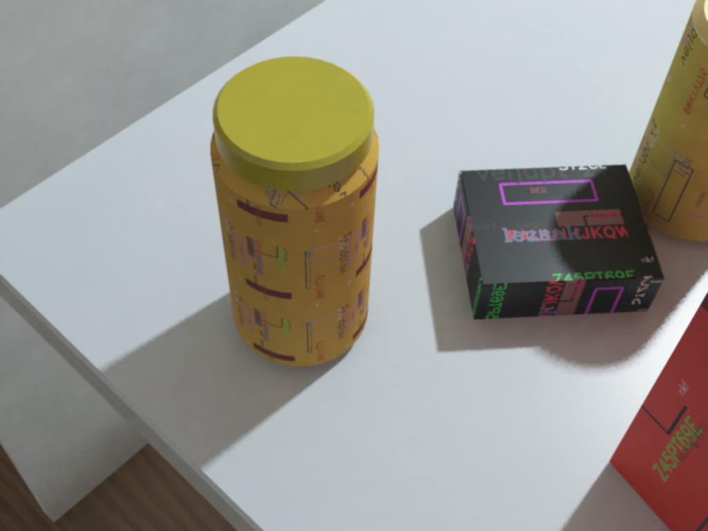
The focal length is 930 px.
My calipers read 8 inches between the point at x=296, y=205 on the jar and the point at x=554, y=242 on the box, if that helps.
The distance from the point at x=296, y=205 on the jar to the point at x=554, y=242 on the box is 8 inches.
